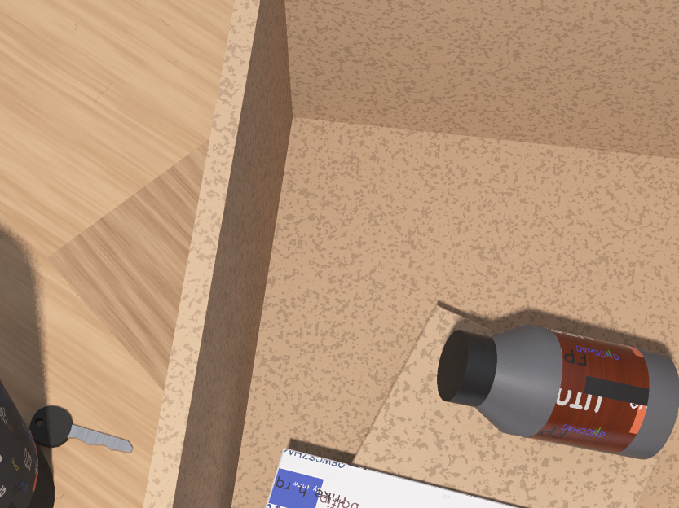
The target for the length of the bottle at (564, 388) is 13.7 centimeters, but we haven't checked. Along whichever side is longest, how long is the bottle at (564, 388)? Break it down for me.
Distance ≈ 63.4 cm
Endpoints: (438, 362), (677, 412)
Size in pixels = √((677 - 438)² + (412 - 362)²) = 244 px
Focal length ≈ 1530 px
True size = distance · size in pixels / focal length = 63.4 · 244 / 1530 = 10.1 cm
